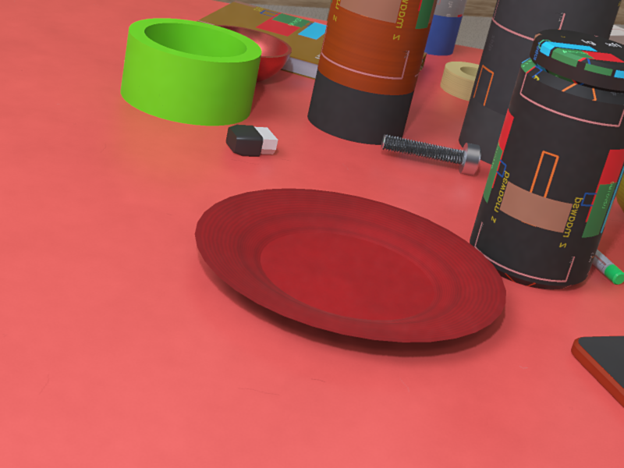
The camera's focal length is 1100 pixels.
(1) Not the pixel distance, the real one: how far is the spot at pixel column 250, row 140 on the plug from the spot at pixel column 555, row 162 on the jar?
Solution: Around 22 centimeters.
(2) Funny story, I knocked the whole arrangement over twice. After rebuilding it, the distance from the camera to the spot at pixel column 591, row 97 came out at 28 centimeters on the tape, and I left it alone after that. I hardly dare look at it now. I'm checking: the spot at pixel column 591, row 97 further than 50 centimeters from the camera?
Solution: No.
